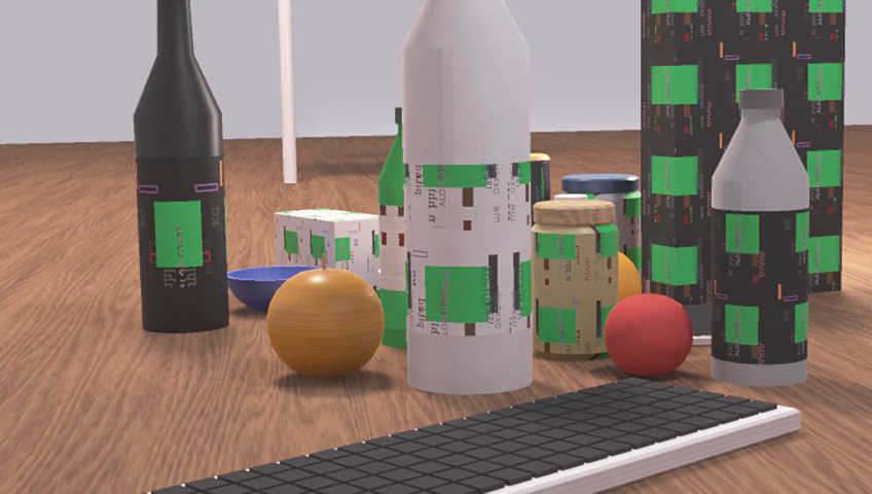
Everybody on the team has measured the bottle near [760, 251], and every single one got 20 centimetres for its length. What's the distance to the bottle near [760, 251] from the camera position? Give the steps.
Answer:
Real size = 20.0 cm, as given
Endpoints: (759, 385), (761, 90)
Apparent size = √((761 - 759)² + (385 - 90)²) = 295 px
Focal length ≈ 1420 px
Distance = focal length · real size / apparent size = 1420 · 20.0 / 295 = 96.3 cm
